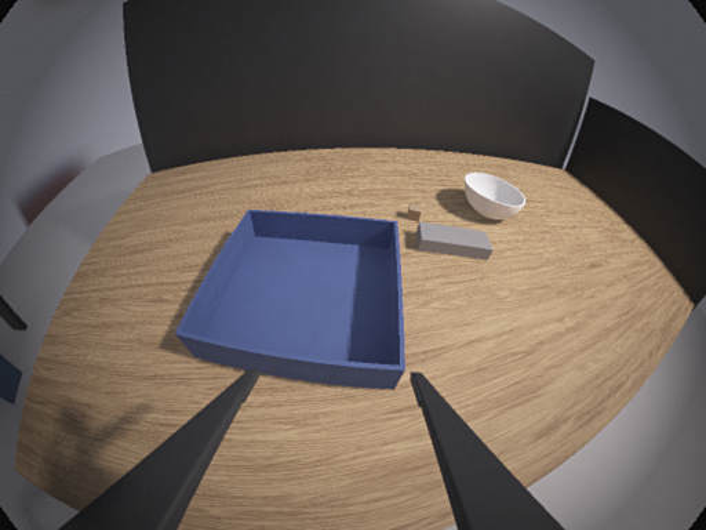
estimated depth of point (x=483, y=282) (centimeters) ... 37.6
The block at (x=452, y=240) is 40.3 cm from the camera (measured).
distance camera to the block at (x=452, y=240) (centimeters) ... 40.3
